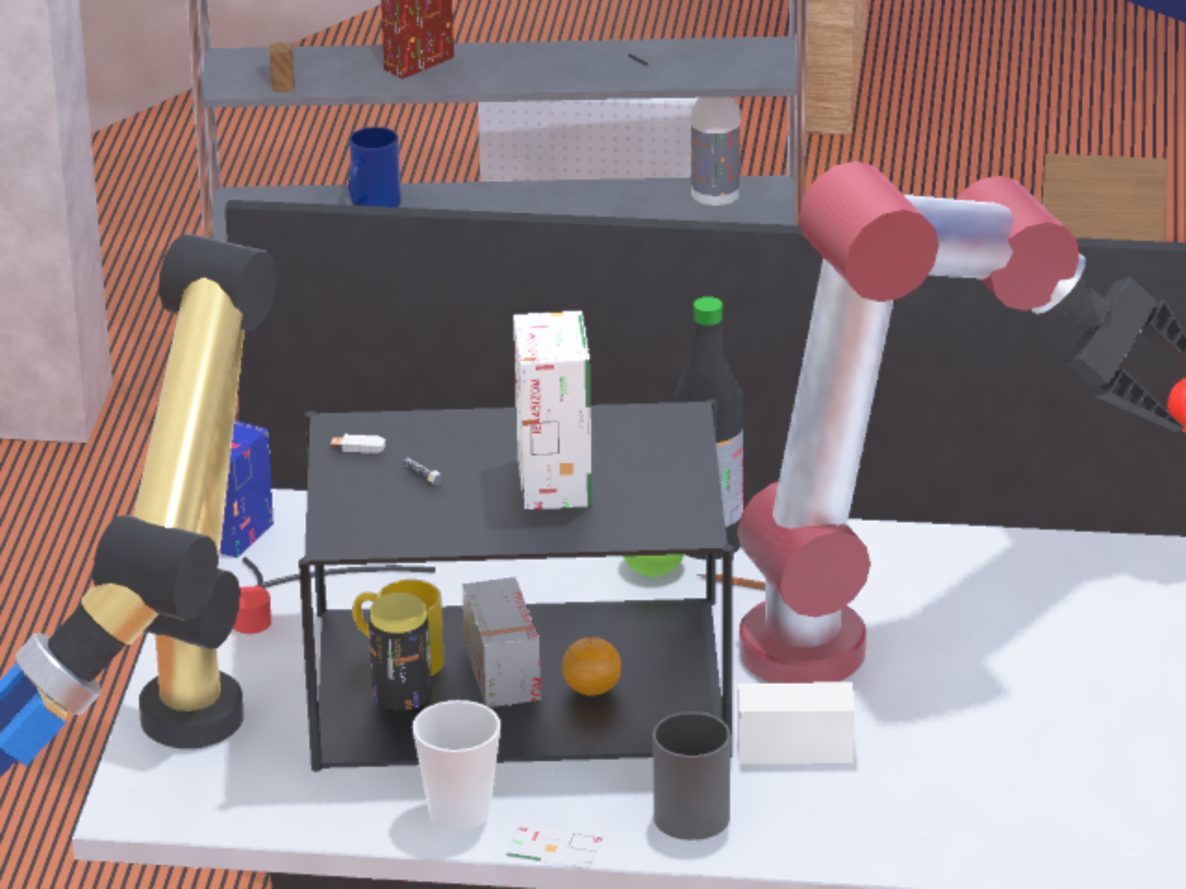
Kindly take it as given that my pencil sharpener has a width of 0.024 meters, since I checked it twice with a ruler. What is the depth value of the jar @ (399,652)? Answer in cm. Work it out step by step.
Real span: about 5.9 cm
Opposite edges: (372, 653), (429, 650)
Span in the image = sqrt((429 - 372)^2 + (653 - 650)^2) = 57 px
Focal length: about 4220 px
Depth = focal length * real span / span in the image = 4220 * 5.9 / 57 = 436.8 cm
